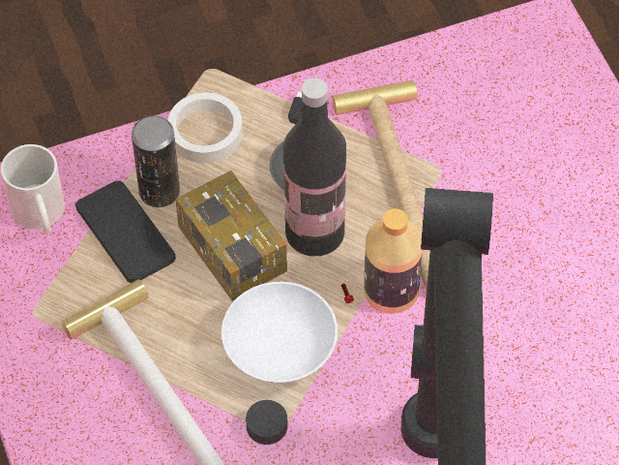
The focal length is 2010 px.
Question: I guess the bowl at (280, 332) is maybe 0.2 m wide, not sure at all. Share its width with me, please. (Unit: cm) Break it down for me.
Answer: Depth ≈ 244.8 cm
Edge pixels: (221, 332), (337, 332)
Span in pixels = 337 − 221 = 116 px
Physical span = depth × span in pixels / focal length = 244.8 × 116 / 2010 = 14.1 cm
